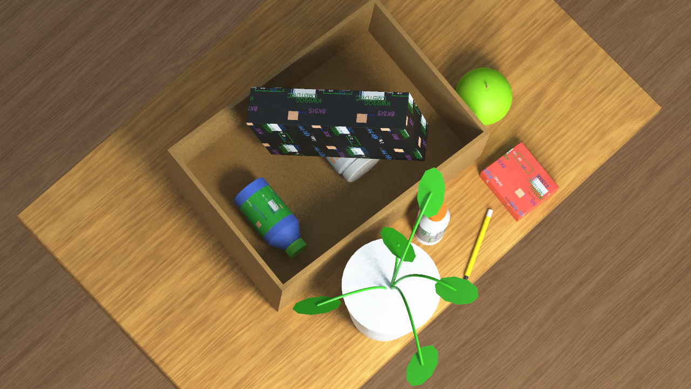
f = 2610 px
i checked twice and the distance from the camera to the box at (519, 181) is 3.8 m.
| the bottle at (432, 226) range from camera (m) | 3.71 |
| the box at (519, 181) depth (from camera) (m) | 3.8 |
